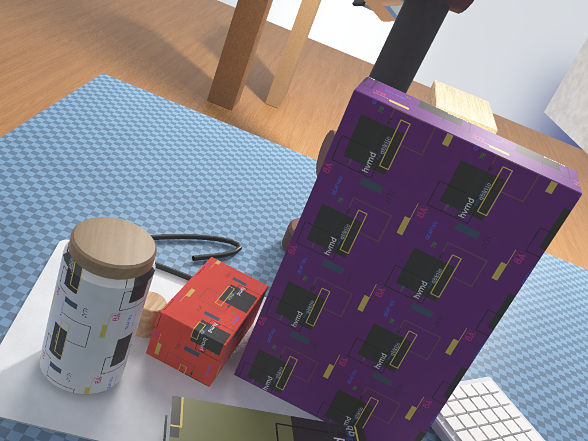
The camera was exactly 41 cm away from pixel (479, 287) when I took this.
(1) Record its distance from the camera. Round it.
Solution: 41 cm
